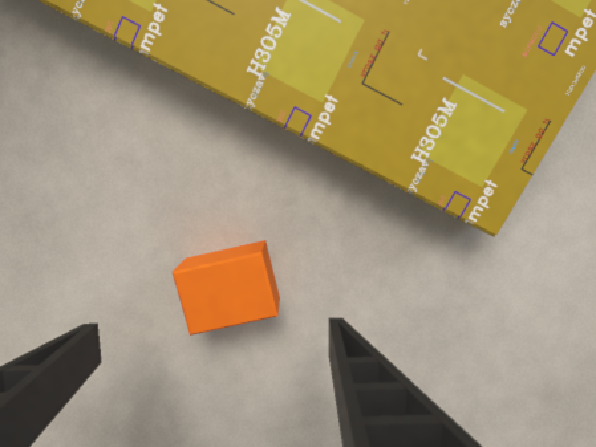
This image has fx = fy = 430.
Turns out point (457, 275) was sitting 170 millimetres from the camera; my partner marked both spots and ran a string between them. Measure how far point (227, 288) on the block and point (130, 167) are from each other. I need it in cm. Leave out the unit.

5.9

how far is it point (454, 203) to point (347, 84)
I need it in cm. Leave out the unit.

5.4

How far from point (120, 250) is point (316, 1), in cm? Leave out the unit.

11.4

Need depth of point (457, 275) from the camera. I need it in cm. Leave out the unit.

17

